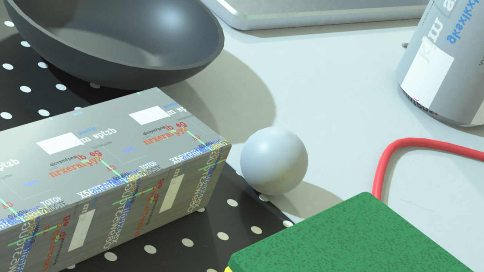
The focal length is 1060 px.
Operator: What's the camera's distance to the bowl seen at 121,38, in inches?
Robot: It's 23.5 inches away.
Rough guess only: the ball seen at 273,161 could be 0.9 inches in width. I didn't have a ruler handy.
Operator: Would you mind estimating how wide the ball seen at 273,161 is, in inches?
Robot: 1.3 inches
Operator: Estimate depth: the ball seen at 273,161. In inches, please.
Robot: The depth is 19.8 inches.
